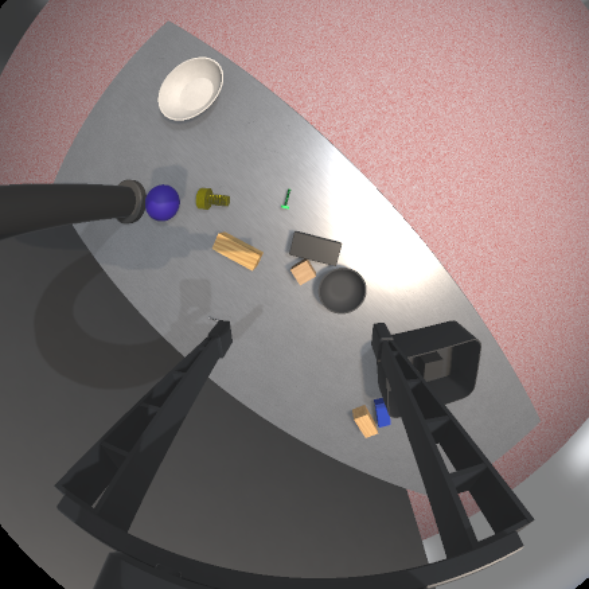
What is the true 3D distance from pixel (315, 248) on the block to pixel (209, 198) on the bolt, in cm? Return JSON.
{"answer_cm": 20}
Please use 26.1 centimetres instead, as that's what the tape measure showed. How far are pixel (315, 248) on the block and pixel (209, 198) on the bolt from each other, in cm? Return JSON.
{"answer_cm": 26.1}
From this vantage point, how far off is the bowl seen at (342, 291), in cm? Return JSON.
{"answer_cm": 59.2}
